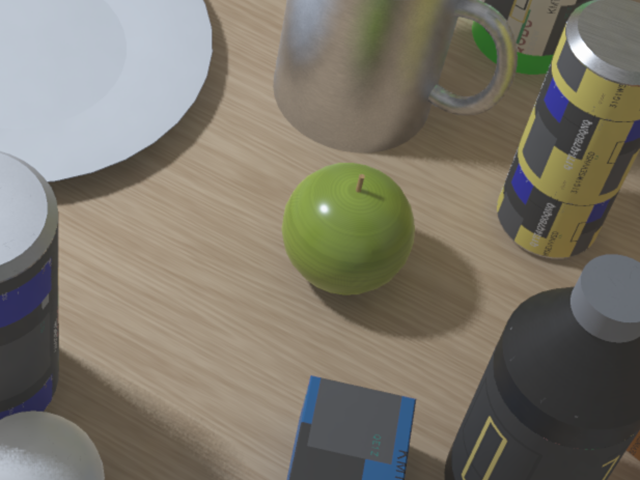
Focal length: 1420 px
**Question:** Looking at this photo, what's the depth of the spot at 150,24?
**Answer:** 75.6 centimeters

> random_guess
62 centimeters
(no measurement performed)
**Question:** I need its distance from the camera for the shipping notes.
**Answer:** 75.6 centimeters

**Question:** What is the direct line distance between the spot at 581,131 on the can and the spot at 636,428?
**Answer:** 15.1 centimeters

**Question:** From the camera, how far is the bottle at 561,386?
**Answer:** 52.5 centimeters

